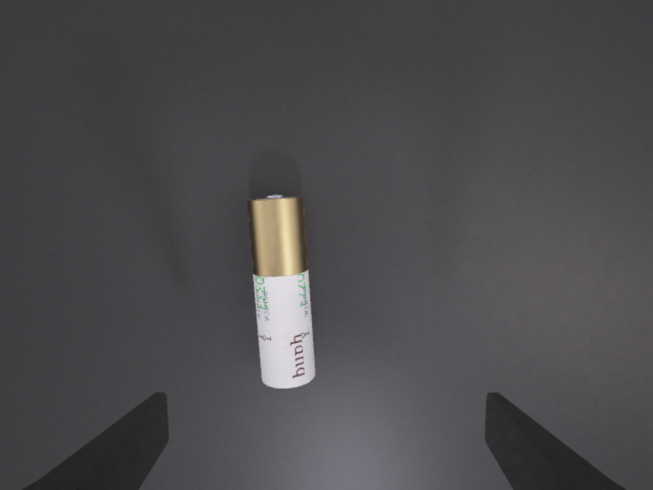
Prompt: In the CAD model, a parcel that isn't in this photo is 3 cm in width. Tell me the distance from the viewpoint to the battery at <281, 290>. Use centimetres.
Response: Its depth is about 14.4 centimeters.

